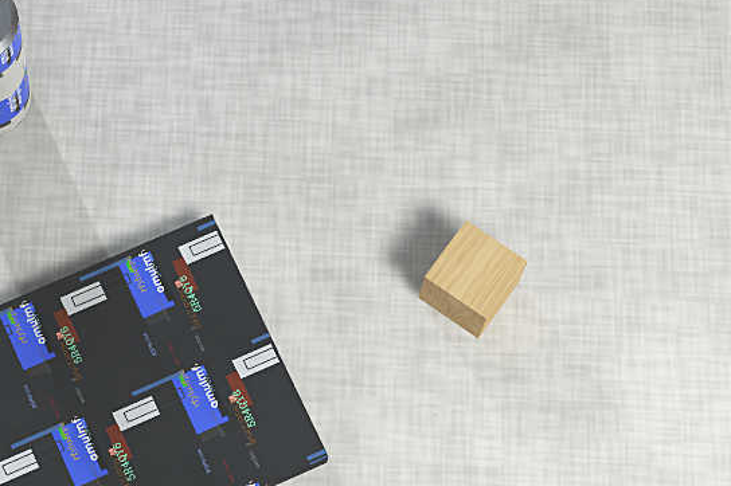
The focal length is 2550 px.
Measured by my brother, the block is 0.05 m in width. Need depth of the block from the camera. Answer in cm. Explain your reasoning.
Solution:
Physical size = 5.0 cm (as stated)
Edges: (439, 255), (504, 301)
Apparent size = sqrt((504 - 439)^2 + (301 - 255)^2) = 80 px
Distance = focal length * physical size / apparent size = 2550 * 5.0 / 80 = 159.4 cm
